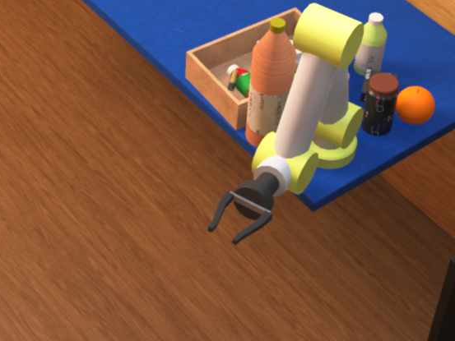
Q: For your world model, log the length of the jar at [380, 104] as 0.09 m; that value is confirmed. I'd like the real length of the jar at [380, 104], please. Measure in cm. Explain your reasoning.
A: True size = 9.0 cm (as stated)
There's nothing to calculate: the length is 9.0 cm.
